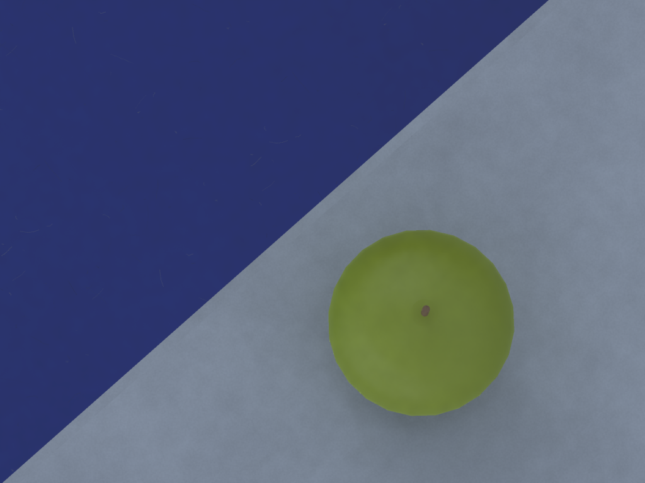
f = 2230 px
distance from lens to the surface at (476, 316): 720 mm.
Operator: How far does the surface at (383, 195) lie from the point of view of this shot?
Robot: 780 mm
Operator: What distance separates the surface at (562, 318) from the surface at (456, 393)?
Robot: 66 mm
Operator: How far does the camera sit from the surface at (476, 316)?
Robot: 720 mm
